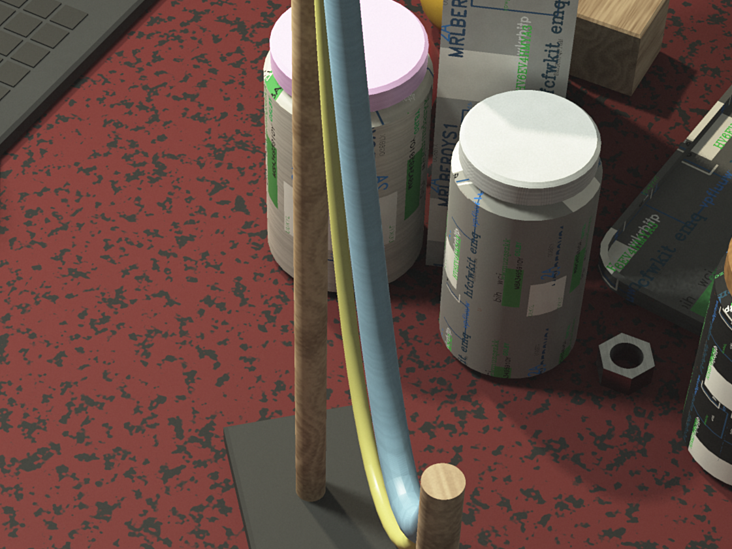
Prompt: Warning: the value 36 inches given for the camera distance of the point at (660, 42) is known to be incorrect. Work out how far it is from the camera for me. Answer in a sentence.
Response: That's 43.7 inches.

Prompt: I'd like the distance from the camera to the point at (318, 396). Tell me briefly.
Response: 32.4 inches from the camera.

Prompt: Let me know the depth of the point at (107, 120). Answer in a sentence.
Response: It's about 42.1 inches away.

